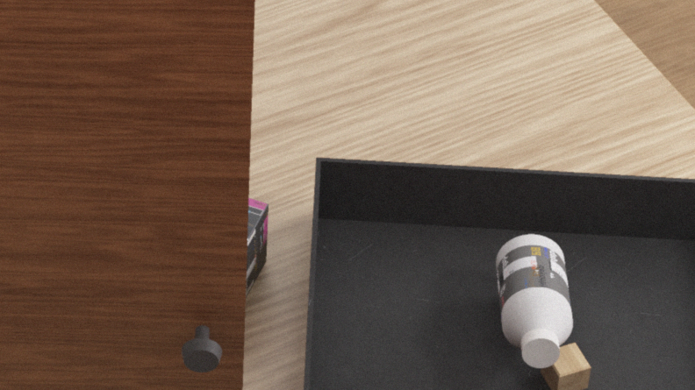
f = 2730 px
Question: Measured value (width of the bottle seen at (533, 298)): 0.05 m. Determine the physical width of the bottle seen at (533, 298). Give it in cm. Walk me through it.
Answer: Physical span = 5.0 cm (from the question)
There's nothing to calculate: the width is 5.0 cm.
